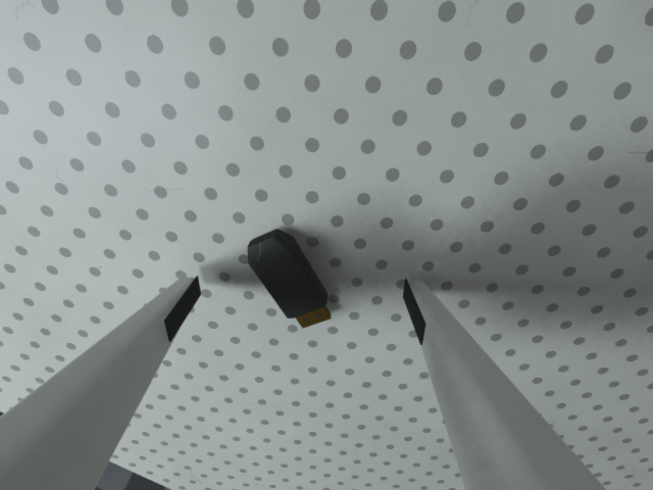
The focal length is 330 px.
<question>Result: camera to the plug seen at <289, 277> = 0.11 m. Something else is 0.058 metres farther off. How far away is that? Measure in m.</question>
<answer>Going by the figure you gave, it's 0.168 metres.</answer>
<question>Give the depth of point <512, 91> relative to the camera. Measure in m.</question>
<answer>It's 0.087 metres away.</answer>
